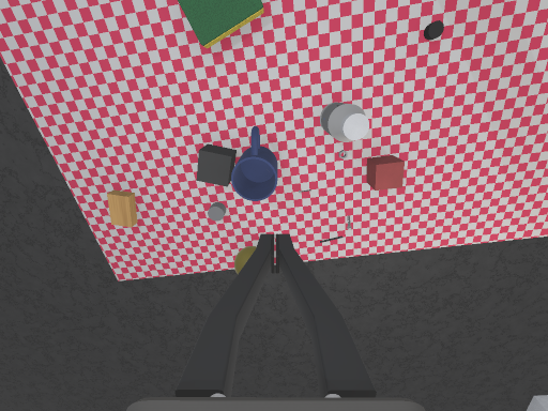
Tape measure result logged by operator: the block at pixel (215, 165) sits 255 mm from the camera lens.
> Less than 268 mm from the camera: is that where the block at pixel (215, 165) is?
yes
